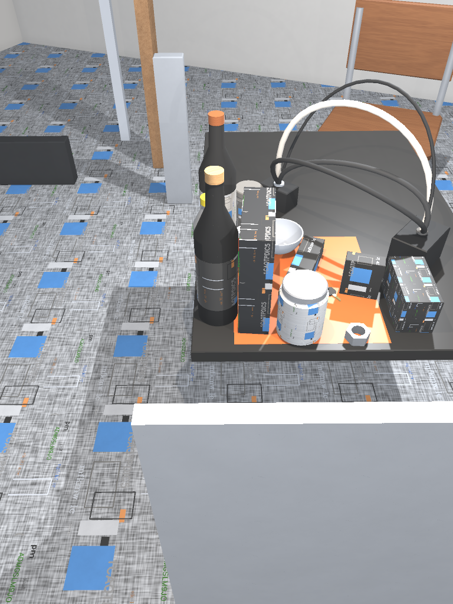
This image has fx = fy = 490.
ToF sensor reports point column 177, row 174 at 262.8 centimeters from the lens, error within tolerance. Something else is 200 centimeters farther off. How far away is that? 462.8 centimeters
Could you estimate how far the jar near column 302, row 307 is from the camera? About 93.8 centimeters
